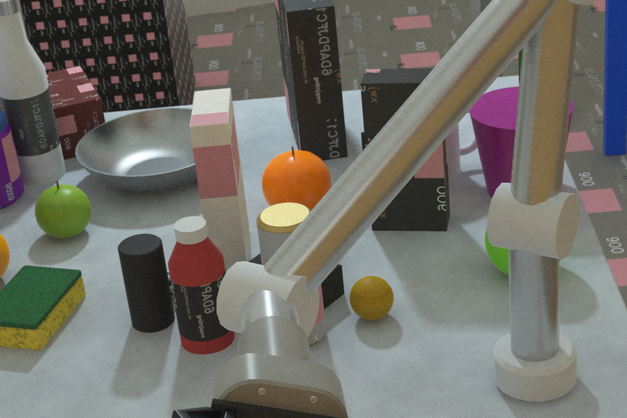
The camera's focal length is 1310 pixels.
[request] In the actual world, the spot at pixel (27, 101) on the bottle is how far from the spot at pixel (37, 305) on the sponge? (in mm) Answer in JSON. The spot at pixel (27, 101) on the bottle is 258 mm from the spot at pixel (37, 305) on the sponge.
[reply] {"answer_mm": 258}
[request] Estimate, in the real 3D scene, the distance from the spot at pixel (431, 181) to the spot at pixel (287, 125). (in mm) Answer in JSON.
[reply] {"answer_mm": 263}
